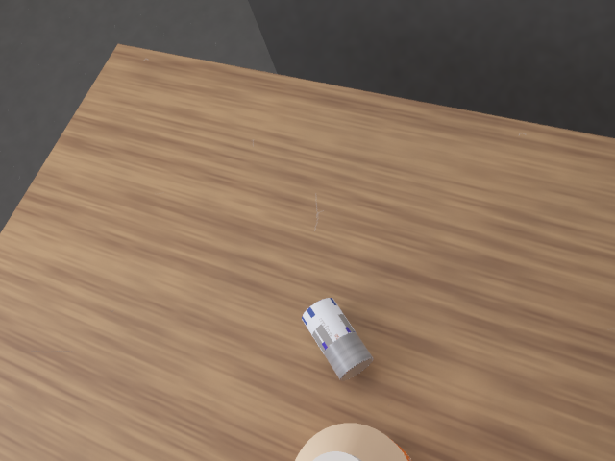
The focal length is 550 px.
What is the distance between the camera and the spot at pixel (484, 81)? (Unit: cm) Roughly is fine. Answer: Approx. 74 cm.
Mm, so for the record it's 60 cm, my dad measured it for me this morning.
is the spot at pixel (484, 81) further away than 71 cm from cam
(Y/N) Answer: N.
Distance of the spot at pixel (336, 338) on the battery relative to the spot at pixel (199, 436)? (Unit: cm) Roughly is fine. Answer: Approx. 10 cm.
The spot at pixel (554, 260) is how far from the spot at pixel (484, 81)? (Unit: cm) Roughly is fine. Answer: Approx. 35 cm.
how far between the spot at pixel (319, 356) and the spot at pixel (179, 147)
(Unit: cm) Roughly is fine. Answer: Approx. 18 cm.
